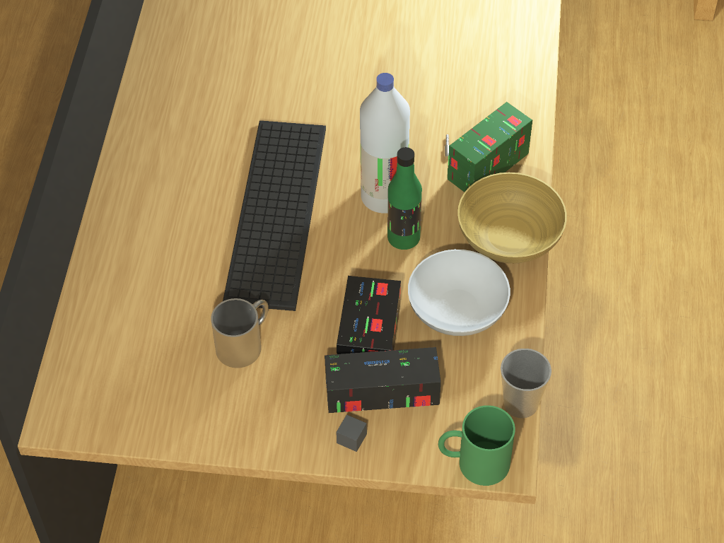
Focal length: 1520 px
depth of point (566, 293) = 3.56 m
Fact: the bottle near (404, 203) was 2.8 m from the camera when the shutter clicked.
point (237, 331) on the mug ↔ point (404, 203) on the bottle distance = 0.39 m
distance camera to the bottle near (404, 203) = 2.8 m
